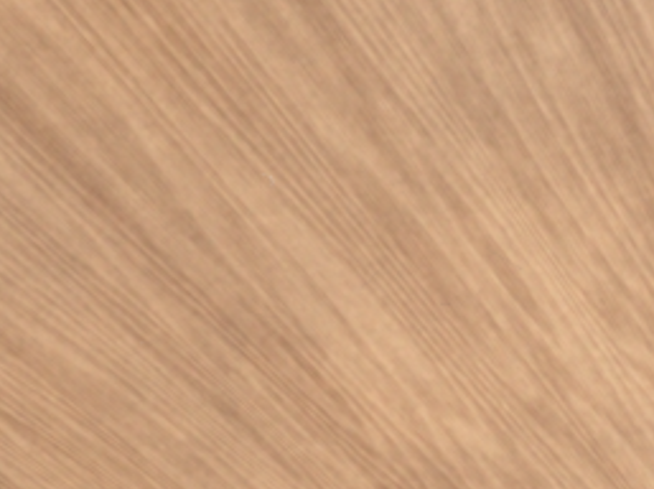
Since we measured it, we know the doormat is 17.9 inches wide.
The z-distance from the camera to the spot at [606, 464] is 10.7 inches.
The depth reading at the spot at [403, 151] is 8 inches.
